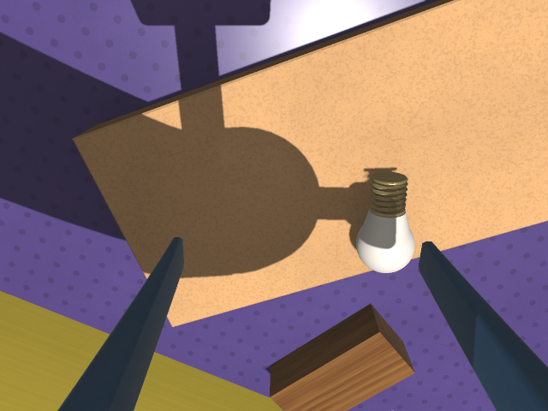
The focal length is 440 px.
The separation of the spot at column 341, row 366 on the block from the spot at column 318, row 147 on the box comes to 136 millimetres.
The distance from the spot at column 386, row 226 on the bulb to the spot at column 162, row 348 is 180 millimetres.
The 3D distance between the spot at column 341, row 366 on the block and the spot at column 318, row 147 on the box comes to 136 millimetres.
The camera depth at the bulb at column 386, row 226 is 197 millimetres.
